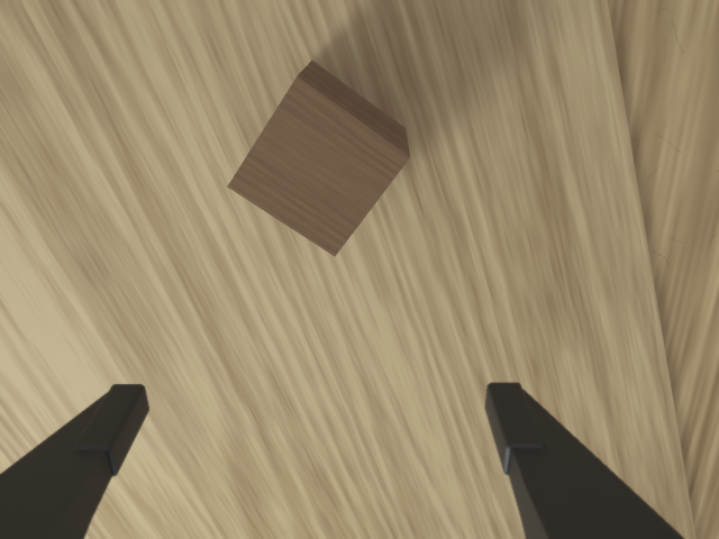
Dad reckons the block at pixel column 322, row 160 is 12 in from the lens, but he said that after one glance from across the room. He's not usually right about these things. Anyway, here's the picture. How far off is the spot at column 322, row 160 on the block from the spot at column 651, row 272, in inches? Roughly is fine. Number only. 6
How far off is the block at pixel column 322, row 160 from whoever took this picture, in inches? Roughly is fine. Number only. 8
